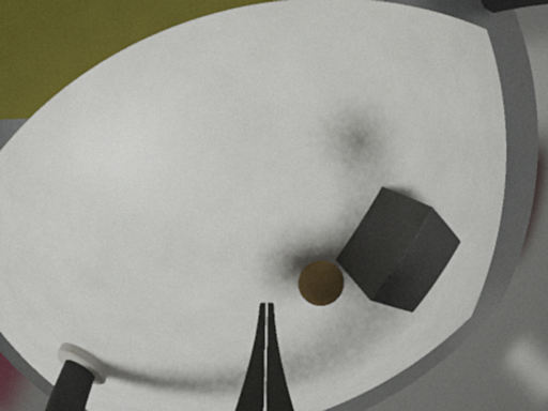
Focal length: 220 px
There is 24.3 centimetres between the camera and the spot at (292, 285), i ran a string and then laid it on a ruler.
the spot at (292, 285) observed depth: 24.3 centimetres.
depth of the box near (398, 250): 17.2 centimetres.
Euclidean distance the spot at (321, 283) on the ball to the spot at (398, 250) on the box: 7.7 centimetres.
